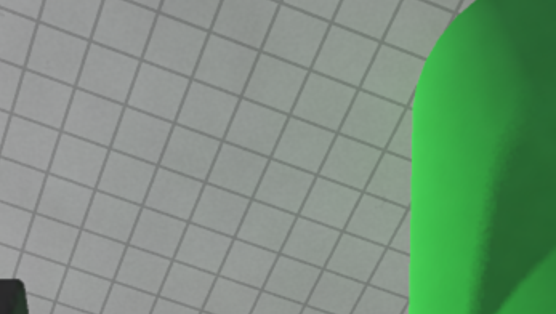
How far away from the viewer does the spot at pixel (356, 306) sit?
The depth is 0.191 m.
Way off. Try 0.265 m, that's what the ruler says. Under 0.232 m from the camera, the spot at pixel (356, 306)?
No.
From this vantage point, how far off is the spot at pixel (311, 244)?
It's 0.256 m away.
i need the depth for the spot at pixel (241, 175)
0.247 m from the camera.
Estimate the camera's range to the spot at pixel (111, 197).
That's 0.251 m.
